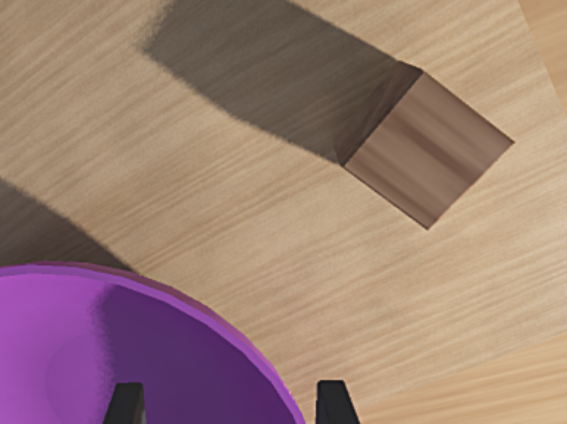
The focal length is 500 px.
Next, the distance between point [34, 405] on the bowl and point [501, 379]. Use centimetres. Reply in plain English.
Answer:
Point [34, 405] on the bowl and point [501, 379] are 20 centimetres apart.
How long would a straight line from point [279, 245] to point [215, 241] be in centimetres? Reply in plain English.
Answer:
Point [279, 245] and point [215, 241] are 2.5 centimetres apart.
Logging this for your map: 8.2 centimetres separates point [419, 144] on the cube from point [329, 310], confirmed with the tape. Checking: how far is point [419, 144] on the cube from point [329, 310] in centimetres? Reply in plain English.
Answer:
A straight line from point [419, 144] on the cube to point [329, 310] would be 8.2 centimetres long.
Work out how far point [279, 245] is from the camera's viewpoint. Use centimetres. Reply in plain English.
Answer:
The range from the camera to point [279, 245] is 18.8 centimetres.
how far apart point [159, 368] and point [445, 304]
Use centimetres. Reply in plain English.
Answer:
The 3D distance between point [159, 368] and point [445, 304] comes to 11.7 centimetres.
